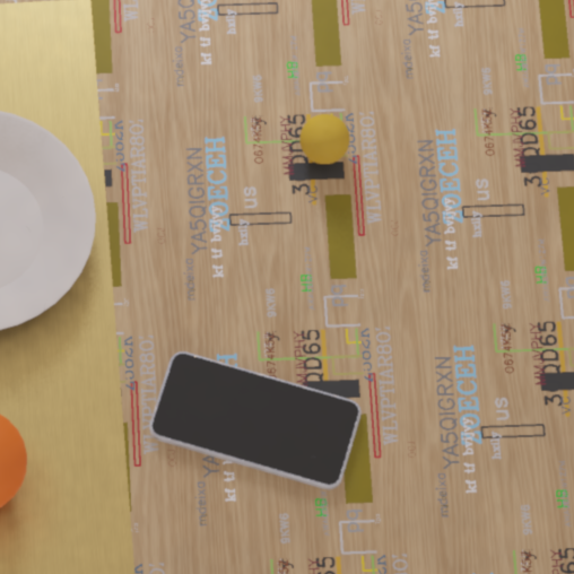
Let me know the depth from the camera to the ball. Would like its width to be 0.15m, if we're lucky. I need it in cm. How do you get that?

Physical size ≈ 3.8 cm
Edges: (307, 156), (341, 121)
Apparent size = √((341 - 307)² + (156 - 121)²) = 49 px
Focal length ≈ 3100 px
Distance = focal length × physical size / apparent size = 3100 × 3.8 / 49 = 240.4 cm
